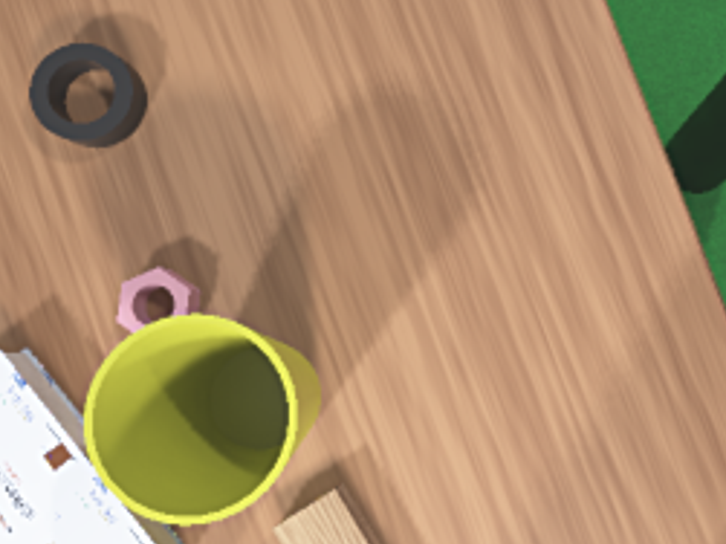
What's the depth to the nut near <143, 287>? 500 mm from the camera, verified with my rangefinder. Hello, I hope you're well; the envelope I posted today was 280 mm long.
500 mm
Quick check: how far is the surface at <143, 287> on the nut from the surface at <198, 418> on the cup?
around 70 mm
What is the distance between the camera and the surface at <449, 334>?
around 491 mm
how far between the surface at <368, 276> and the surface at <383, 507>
around 119 mm
